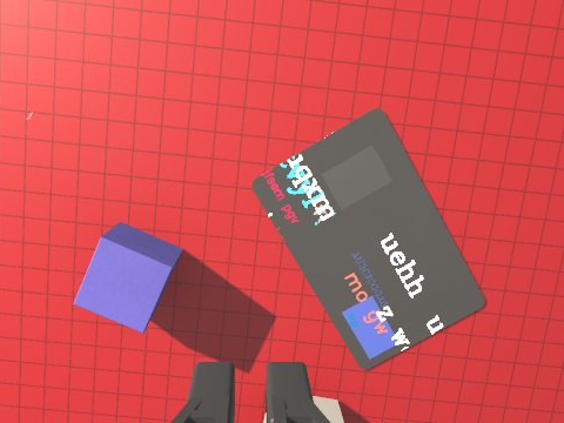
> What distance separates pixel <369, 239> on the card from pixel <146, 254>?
8.1cm
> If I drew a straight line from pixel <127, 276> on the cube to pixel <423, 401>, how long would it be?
12.5cm
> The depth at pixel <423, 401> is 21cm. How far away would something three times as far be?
63cm
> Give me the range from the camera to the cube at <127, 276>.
16.8cm
